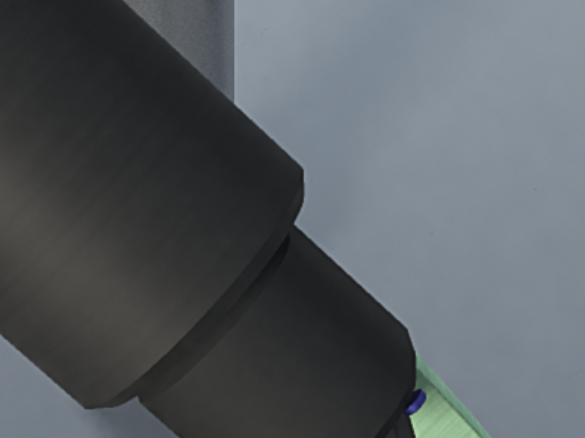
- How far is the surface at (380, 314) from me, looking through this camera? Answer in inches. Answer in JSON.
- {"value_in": 13.1}
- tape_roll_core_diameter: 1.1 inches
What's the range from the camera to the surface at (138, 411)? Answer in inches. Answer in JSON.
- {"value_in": 27.4}
